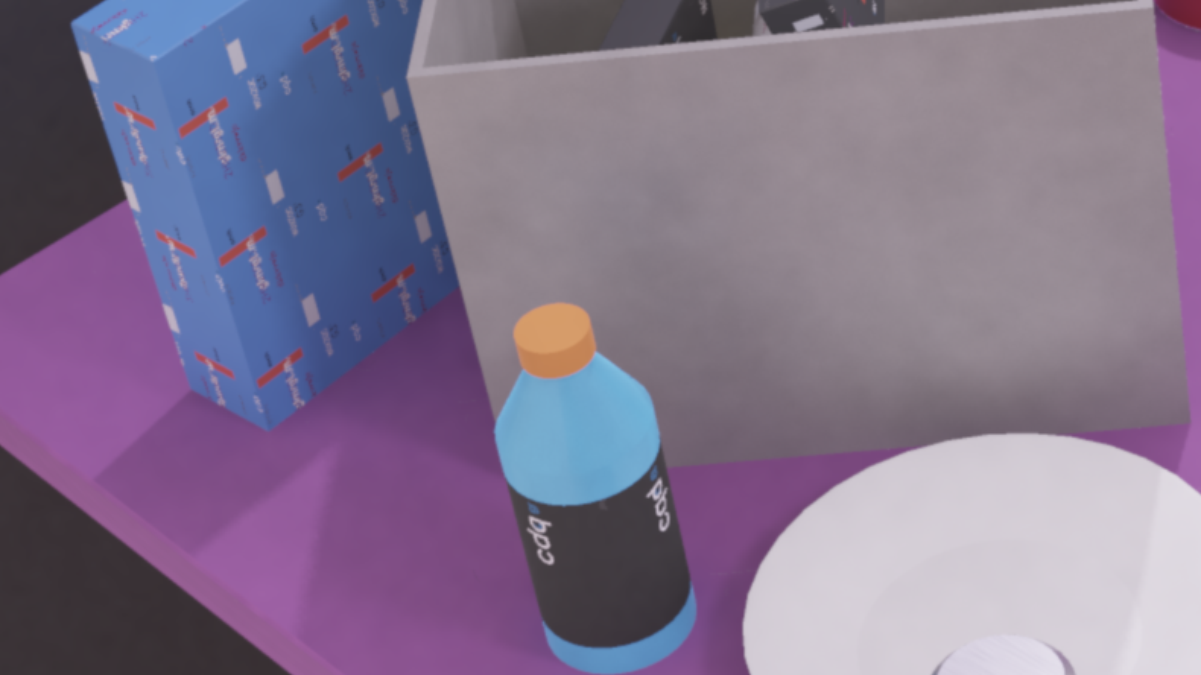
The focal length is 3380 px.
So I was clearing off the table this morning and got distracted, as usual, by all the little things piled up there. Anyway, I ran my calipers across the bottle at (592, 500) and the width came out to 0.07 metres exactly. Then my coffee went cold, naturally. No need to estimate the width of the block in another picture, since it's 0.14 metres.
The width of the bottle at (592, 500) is 0.07 metres.
